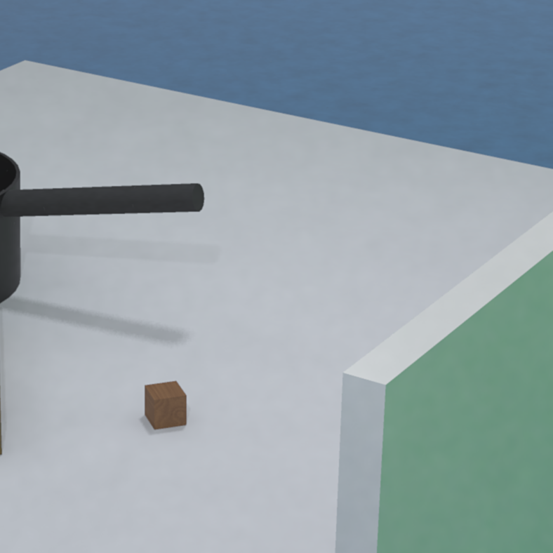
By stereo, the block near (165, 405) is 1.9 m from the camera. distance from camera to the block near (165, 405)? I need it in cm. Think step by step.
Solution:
Distance from the camera = 190.0 cm (as stated)
Answer: 190.0 cm
